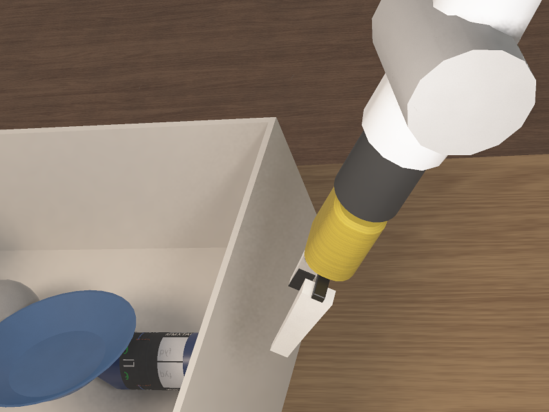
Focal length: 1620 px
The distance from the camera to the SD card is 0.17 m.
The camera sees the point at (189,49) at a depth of 3.2 m.
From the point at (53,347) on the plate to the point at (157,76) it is 1.75 m.
